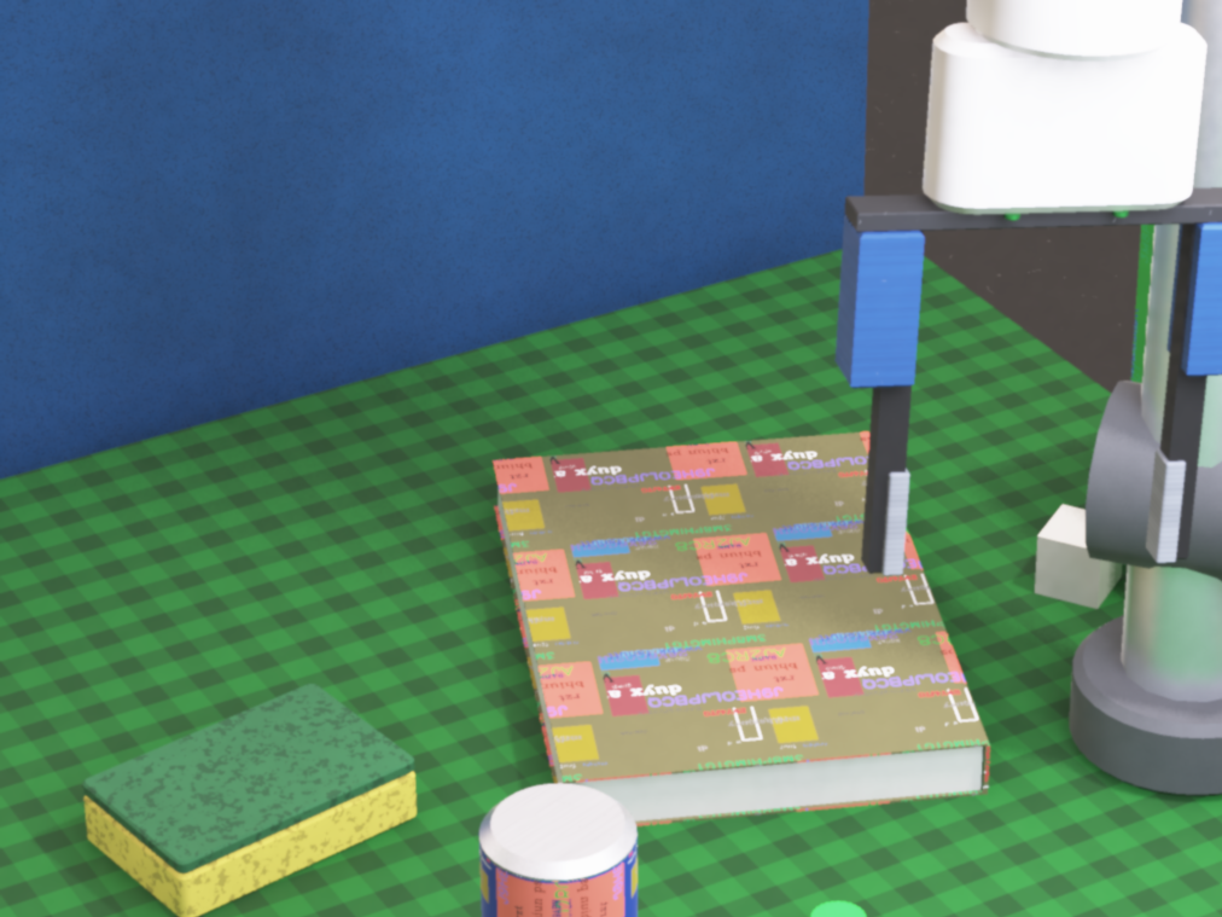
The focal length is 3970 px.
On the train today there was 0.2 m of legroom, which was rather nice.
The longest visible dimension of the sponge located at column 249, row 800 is 0.12 m.
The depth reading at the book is 1.63 m.
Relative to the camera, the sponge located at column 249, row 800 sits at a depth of 1.52 m.
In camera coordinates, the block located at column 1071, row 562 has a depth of 1.69 m.
